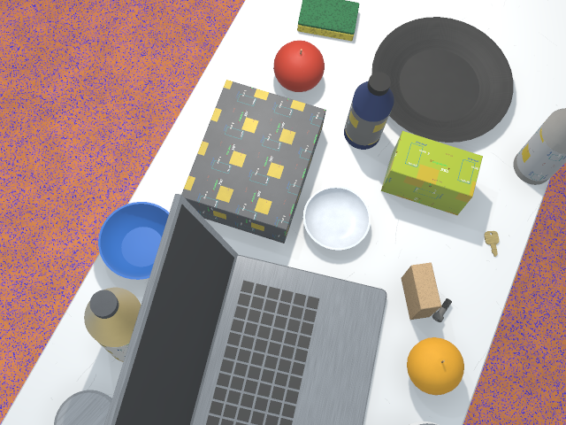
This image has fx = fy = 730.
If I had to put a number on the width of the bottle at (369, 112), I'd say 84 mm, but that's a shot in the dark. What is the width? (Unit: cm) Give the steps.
Distance from the camera ≈ 103.2 cm
Edge pixels: (351, 104), (388, 116)
Apparent size = √((388 - 351)² + (116 - 104)²) = 39 px
Actual size = distance from the camera × apparent size / focal length = 103.2 × 39 / 730 = 5.5 cm
